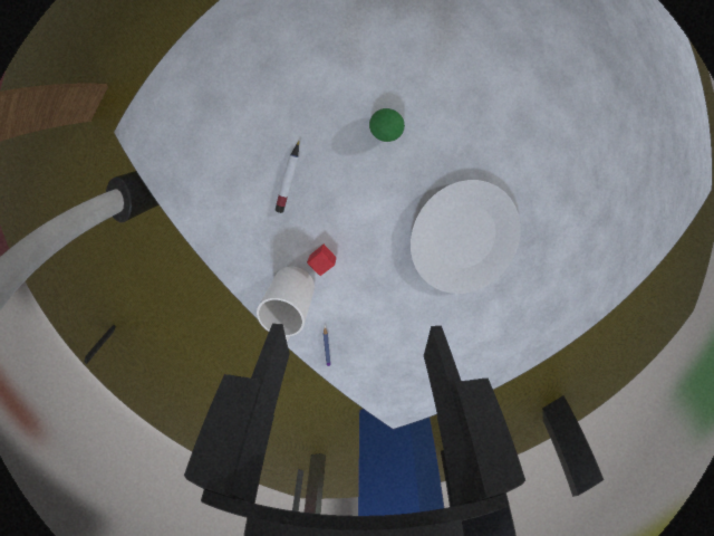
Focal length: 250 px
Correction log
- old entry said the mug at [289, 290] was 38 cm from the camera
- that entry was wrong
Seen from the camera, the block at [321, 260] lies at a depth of 34.6 cm.
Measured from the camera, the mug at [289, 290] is 32.7 cm away.
